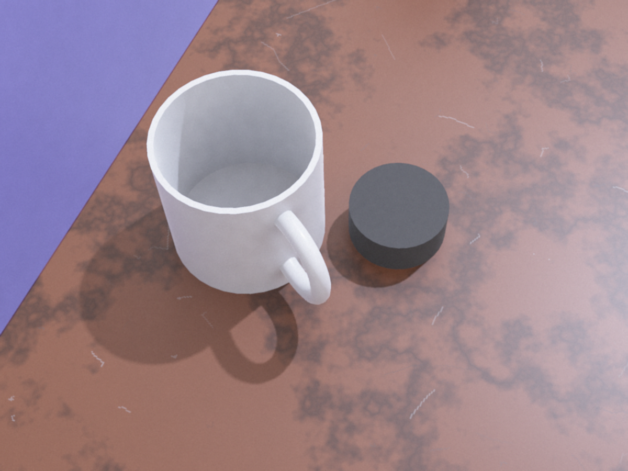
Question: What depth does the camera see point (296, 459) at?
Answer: 47.5 centimeters.

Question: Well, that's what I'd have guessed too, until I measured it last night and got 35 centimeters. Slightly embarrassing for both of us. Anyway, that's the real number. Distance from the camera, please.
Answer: 35 centimeters.

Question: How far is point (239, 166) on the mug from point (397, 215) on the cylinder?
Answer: 7.4 centimeters.

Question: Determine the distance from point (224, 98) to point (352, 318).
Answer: 9.8 centimeters.

